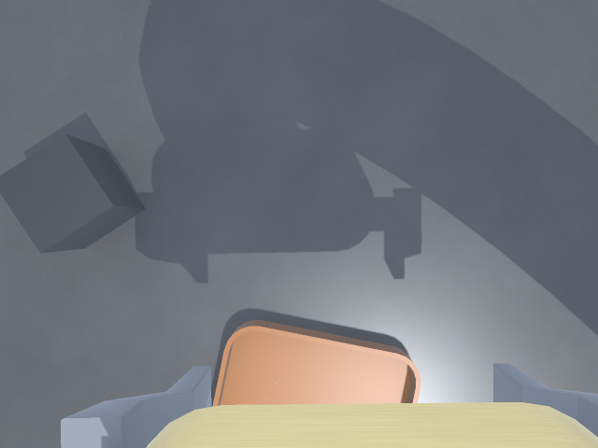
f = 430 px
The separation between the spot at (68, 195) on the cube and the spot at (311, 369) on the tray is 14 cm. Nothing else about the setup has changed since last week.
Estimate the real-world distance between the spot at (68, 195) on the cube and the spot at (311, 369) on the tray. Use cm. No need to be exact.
14
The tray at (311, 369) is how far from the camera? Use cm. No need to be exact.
22
